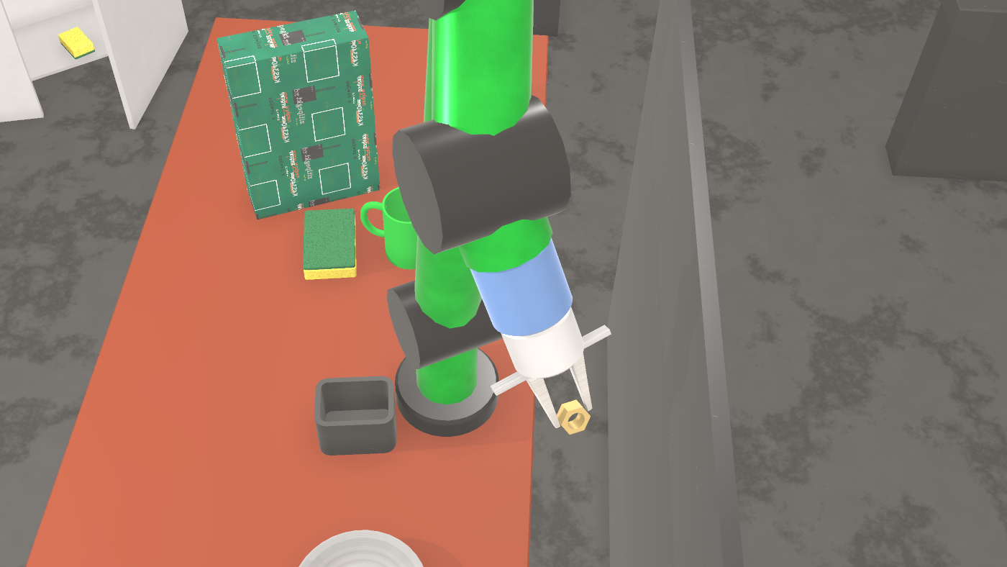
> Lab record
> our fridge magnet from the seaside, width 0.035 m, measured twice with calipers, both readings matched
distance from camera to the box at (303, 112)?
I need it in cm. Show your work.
True size ≈ 19.0 cm
Opposite edges: (235, 129), (373, 101)
Apparent size = √((373 − 235)² + (129 − 101)²) = 141 px
Focal length ≈ 1130 px
Distance from the camera = focal length × true size / apparent size = 1130 × 19.0 / 141 = 152.3 cm
